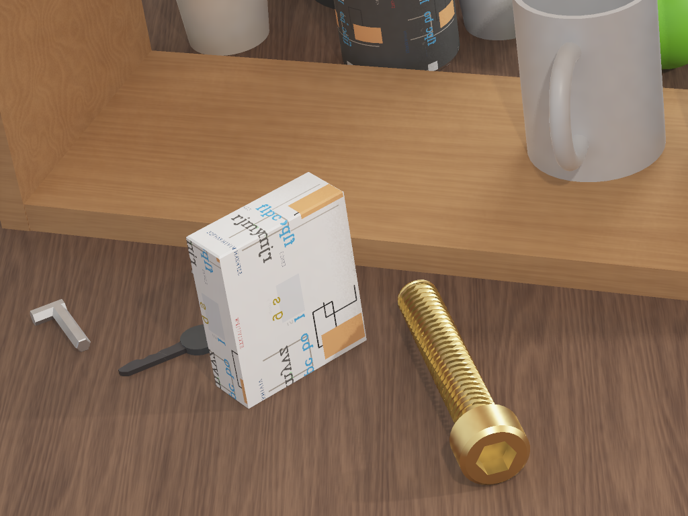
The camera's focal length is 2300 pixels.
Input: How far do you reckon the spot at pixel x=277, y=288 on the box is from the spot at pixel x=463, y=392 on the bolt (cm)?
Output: Around 9.8 cm
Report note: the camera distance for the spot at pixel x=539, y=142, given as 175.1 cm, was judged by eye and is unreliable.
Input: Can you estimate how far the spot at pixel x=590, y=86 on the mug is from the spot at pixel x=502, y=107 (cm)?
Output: Around 10.7 cm
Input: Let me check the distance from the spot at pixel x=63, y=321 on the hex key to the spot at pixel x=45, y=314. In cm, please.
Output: Around 1.4 cm
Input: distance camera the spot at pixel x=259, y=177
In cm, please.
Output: Around 117.4 cm
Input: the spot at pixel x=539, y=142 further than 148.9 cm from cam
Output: No
